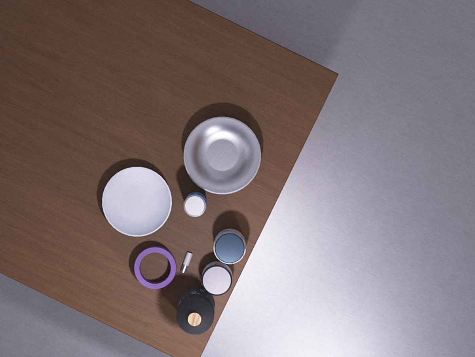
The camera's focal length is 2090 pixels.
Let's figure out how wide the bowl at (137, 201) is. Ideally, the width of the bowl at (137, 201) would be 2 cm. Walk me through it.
Distance ≈ 505.2 cm
Edge pixels: (102, 201), (171, 201)
Size in the image = 171 - 102 = 69 px
Physical size = distance × size in the image / focal length = 505.2 × 69 / 2090 = 16.7 cm
